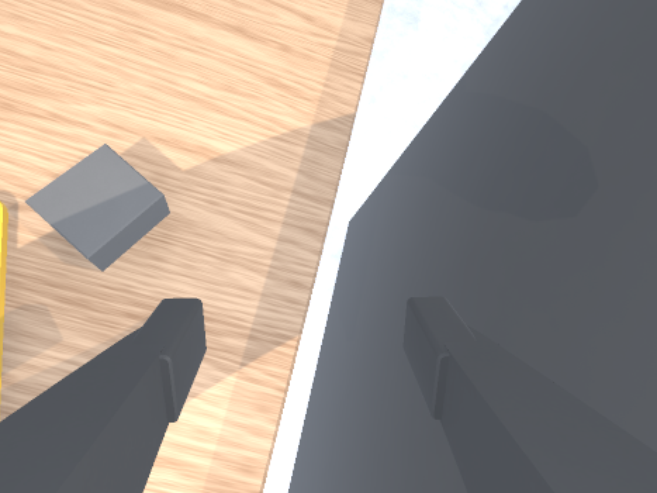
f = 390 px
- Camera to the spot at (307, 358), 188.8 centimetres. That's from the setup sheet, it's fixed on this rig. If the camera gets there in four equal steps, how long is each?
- 47.2 centimetres
